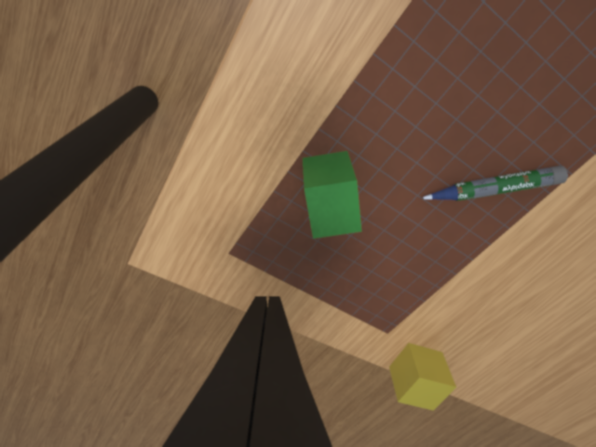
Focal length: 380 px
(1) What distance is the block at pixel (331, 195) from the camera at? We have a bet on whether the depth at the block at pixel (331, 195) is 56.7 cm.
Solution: 33.2 cm
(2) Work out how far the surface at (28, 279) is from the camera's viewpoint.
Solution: 157.6 cm
